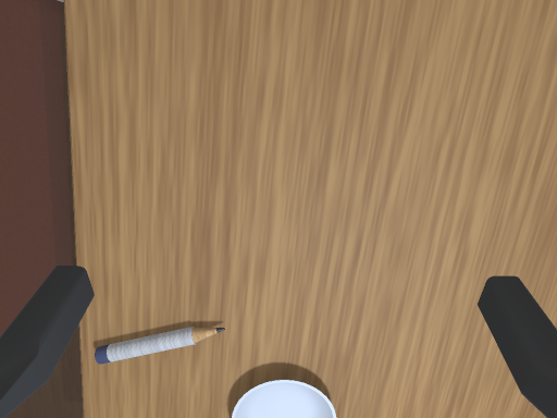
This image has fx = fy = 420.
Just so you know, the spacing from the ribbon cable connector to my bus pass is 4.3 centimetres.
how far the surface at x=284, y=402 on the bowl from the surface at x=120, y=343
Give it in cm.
16.6 centimetres
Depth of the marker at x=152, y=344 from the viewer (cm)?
37.5 centimetres
